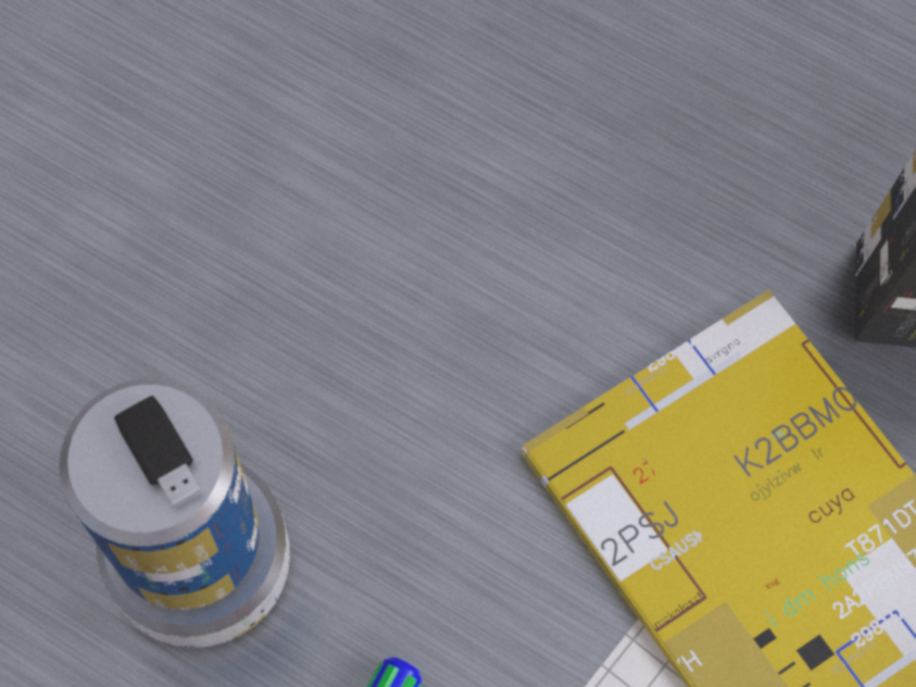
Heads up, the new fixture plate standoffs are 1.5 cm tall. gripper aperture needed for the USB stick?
1.8 cm
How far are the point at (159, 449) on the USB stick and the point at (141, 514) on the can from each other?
2.5 cm
